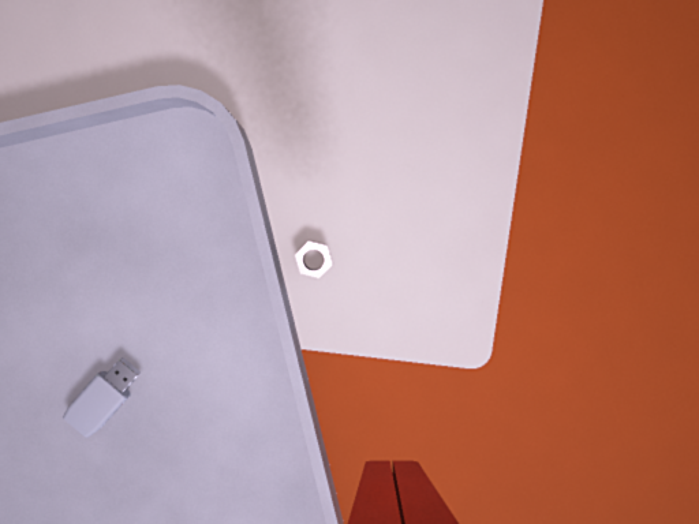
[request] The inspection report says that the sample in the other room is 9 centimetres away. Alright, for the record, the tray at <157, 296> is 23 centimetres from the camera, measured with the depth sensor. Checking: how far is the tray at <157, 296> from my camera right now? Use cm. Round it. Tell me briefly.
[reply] From what you told me, 23 centimetres.
